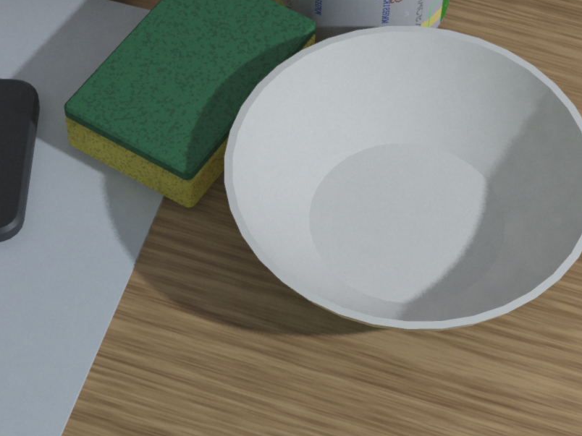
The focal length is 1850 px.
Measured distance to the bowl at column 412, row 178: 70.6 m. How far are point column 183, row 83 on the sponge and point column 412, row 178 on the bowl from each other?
That's roughly 9.5 centimetres.

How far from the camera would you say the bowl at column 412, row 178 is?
I think there's been a mix-up: it looks like 70.6 centimetres, not 70.6 m.

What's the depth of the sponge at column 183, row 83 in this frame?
Estimated at 70.2 centimetres.

